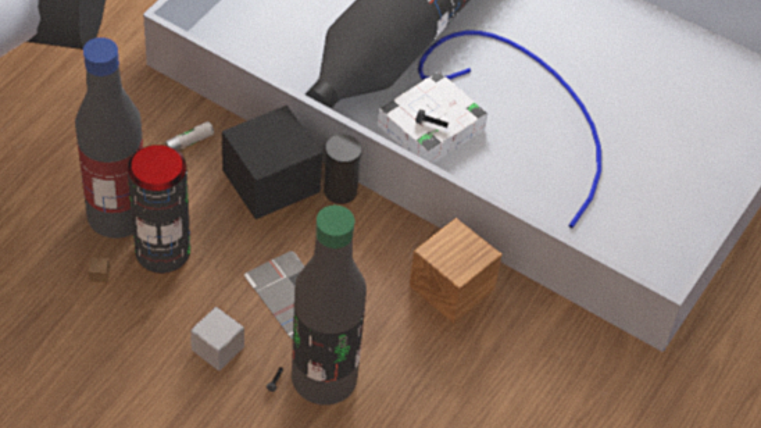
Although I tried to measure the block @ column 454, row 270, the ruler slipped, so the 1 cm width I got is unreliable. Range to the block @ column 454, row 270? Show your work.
Physical size ≈ 7.5 cm
Edge pixels: (424, 243), (485, 295)
Size in the image = √((485 − 424)² + (295 − 243)²) = 80 px
Focal length ≈ 1580 px
Depth = focal length × physical size / size in the image = 1580 × 7.5 / 80 = 148.1 cm
